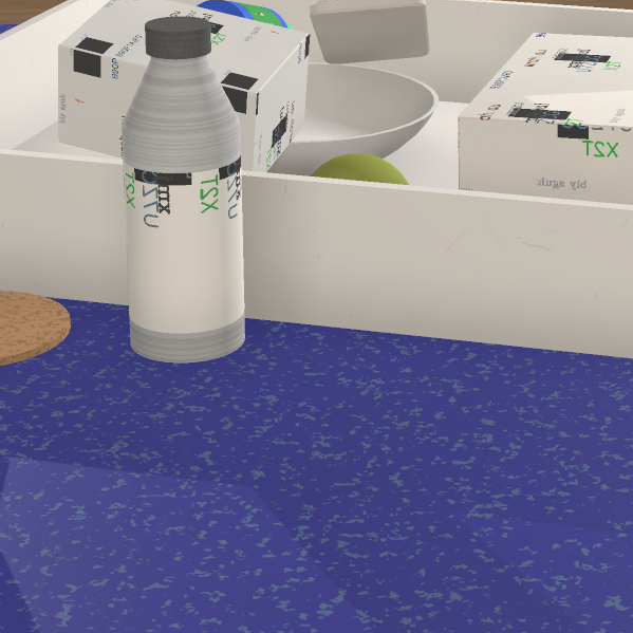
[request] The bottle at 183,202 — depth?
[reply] Approximately 901 mm
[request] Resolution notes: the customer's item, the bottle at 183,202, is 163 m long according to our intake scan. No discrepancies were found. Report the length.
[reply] I think there's been a mix-up: it looks like 163 mm, not 163 m.
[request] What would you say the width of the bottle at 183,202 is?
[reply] Approximately 54 mm
